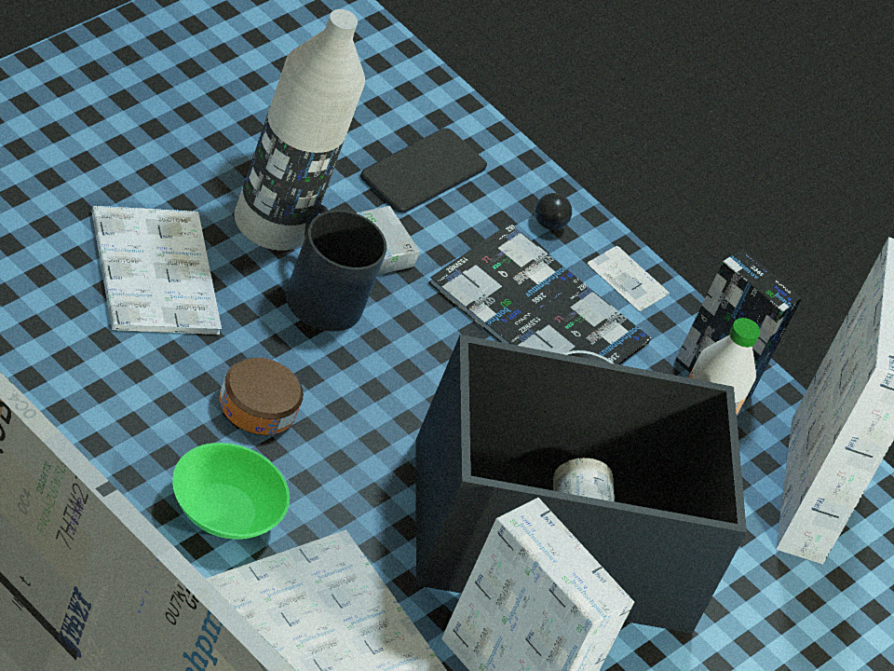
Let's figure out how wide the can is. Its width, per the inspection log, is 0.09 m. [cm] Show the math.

Physical span = 9.0 cm, as given
No estimate is needed, so the answer is 9.0 cm.
